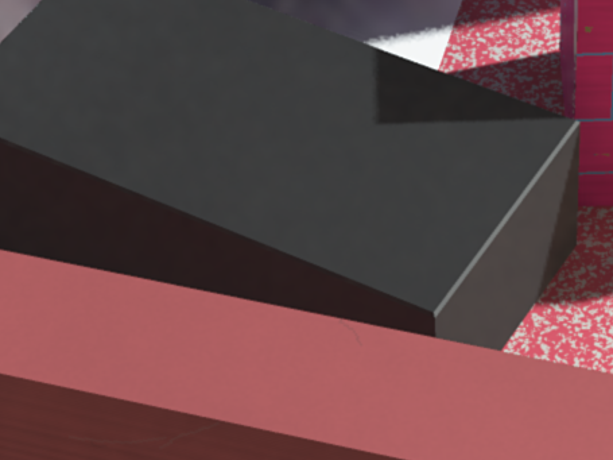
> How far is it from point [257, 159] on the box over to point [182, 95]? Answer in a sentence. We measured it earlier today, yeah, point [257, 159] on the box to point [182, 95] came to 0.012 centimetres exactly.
Roughly 3.1 centimetres. The 0.012 centimetres figure must have the wrong number or unit.
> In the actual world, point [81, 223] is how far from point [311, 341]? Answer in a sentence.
I get 36.6 centimetres.
